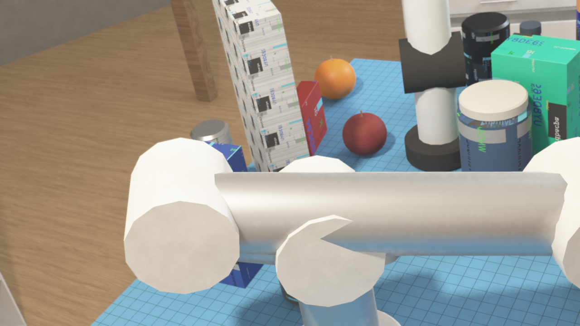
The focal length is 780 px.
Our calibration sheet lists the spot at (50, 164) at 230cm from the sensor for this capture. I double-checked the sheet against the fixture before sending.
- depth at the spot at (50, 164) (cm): 230
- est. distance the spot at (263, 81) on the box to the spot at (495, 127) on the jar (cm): 21.1
